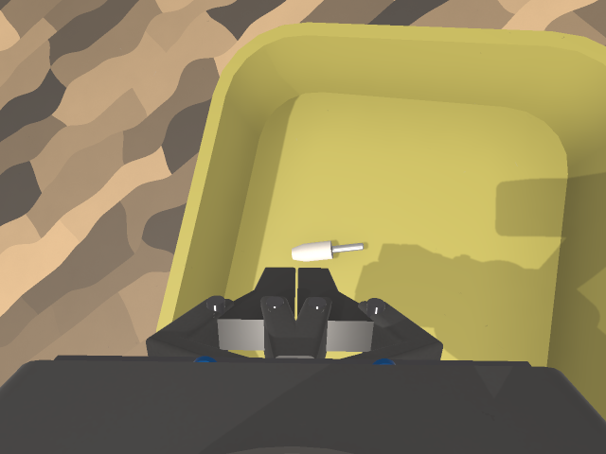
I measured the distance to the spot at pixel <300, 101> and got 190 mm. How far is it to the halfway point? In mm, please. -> 95 mm
